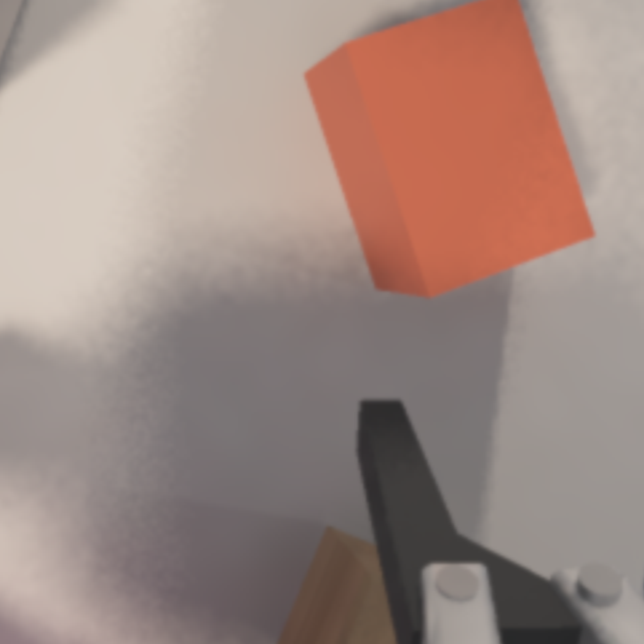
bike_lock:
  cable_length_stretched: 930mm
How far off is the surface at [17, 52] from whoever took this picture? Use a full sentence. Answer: Relative to the camera, the surface at [17, 52] sits at a depth of 158mm.
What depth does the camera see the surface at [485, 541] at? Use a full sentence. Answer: The surface at [485, 541] sits 185mm from the camera.
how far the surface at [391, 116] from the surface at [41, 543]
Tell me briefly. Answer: Straight-line distance, the surface at [391, 116] to the surface at [41, 543]: 90mm.
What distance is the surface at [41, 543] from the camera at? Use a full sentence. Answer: The surface at [41, 543] has a depth from the camera of 166mm.
